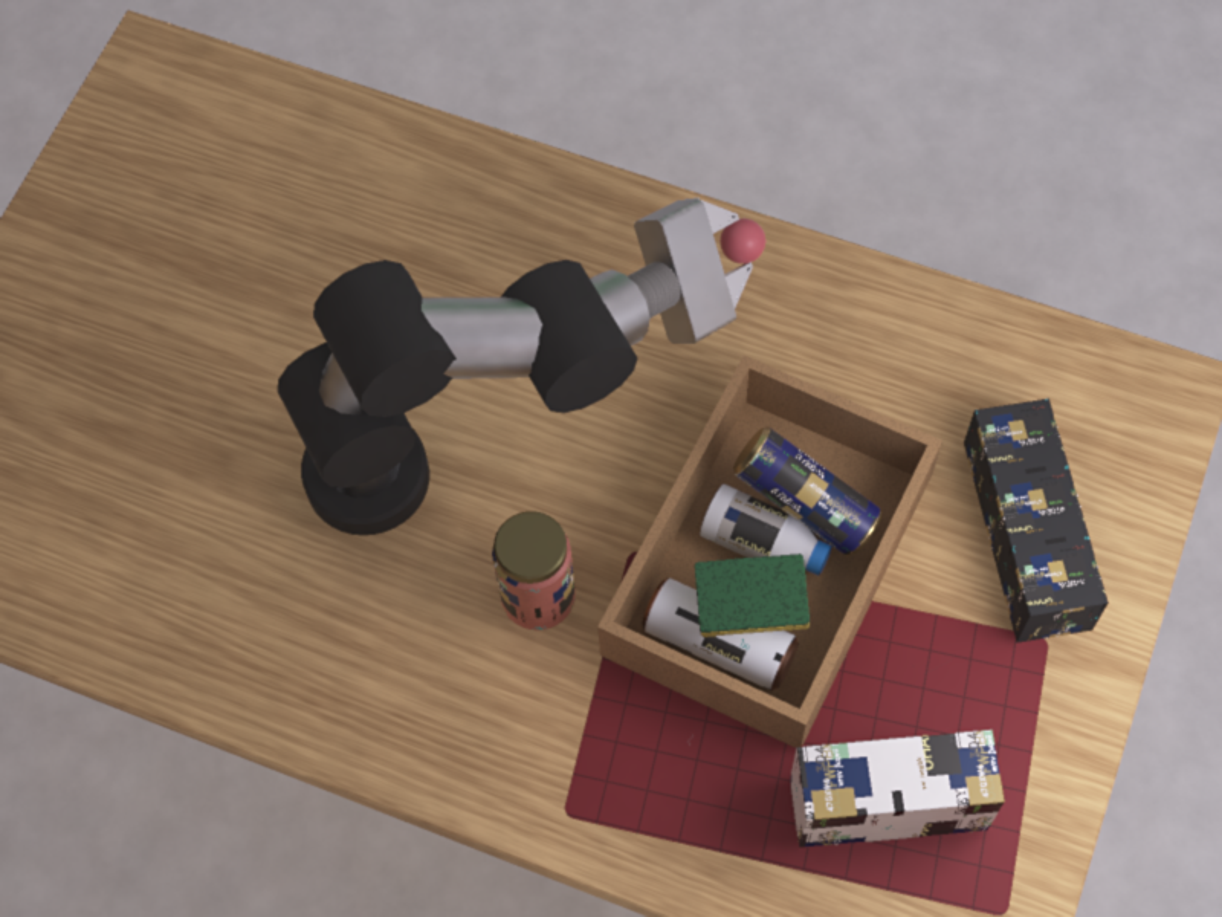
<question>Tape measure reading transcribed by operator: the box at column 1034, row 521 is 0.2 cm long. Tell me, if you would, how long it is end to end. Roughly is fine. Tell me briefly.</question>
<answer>Roughly 0.2 m. The 0.2 cm figure must have the wrong number or unit.</answer>
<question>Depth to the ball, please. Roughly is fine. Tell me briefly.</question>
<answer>Its depth is about 1.8 m.</answer>
